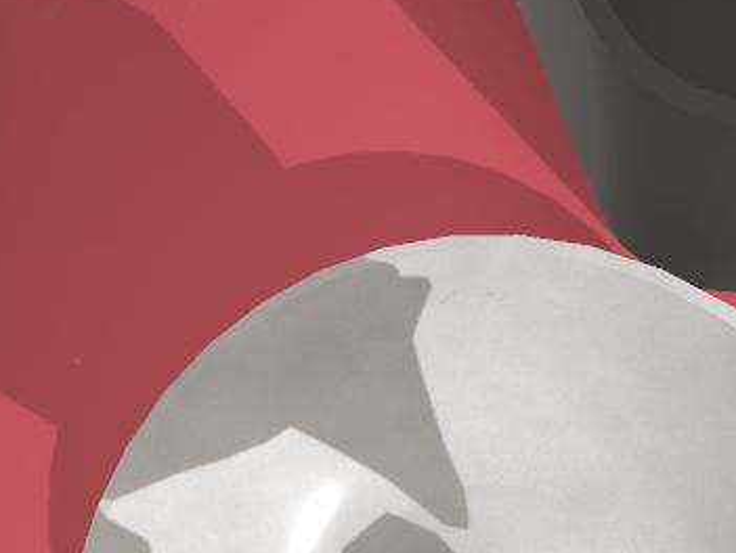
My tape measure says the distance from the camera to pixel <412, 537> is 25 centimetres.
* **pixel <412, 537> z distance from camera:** 25 centimetres
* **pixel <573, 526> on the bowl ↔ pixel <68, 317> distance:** 21.7 centimetres
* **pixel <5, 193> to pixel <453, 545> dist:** 25 centimetres
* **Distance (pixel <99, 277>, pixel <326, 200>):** 10.1 centimetres
